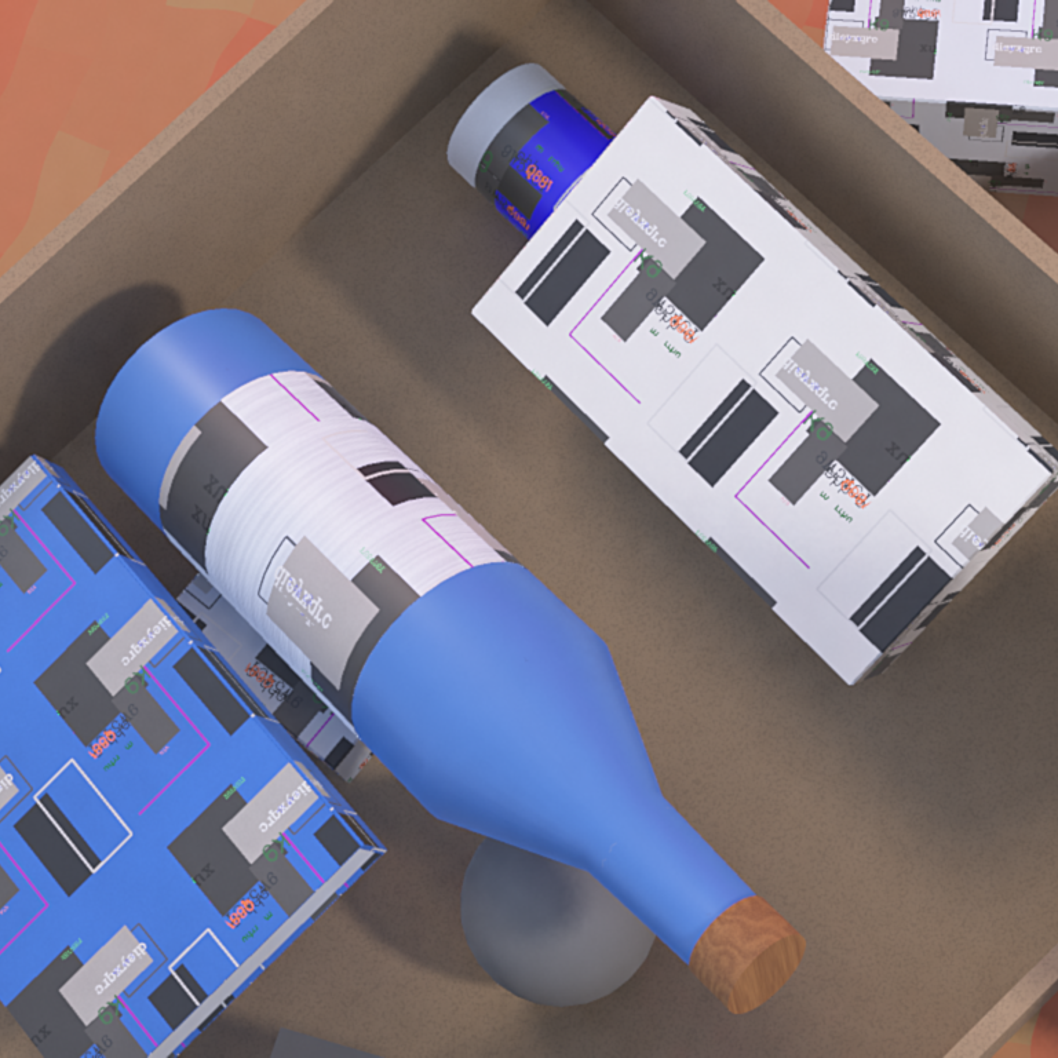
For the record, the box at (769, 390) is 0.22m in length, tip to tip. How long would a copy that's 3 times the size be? 0.66m.
